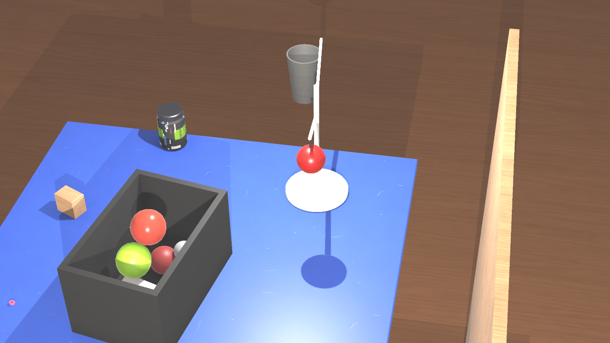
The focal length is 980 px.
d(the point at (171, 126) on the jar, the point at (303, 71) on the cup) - 1.2 feet
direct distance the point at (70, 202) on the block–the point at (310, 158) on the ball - 1.8 feet
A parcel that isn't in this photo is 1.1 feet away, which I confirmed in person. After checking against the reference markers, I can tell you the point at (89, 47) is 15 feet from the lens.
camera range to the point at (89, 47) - 15 feet
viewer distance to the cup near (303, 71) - 7.1 feet
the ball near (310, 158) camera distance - 6.4 feet
